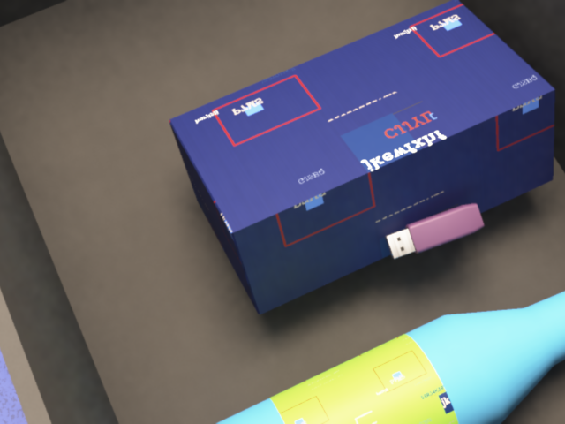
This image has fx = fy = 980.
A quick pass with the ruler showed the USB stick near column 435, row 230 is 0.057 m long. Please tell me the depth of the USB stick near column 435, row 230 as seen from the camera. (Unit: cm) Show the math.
Physical span ~ 5.7 cm (your figure)
Endpoints: (388, 247), (479, 214)
Apparent span = sqrt((479 - 388)**2 + (247 - 214)**2) = 97 px
Distance from the camera = focal length * physical span / apparent span = 980 * 5.7 / 97 = 57.6 cm
